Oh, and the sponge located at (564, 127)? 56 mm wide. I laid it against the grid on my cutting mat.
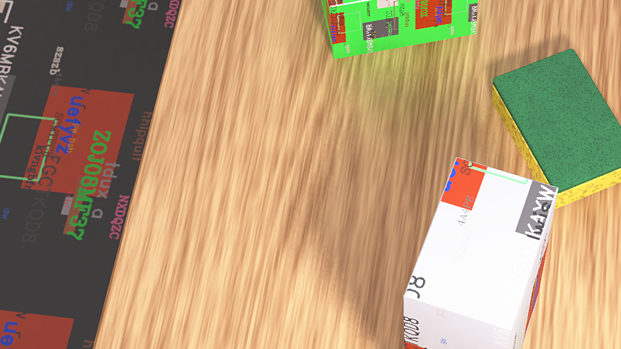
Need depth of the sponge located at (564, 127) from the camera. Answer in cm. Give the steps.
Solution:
Real size = 5.6 cm (your figure)
Opposite edges: (519, 151), (606, 103)
Apparent size = √((606 - 519)² + (151 - 103)²) = 99 px
Focal length ≈ 1410 px
Depth = focal length · real size / apparent size = 1410 · 5.6 / 99 = 79.8 cm
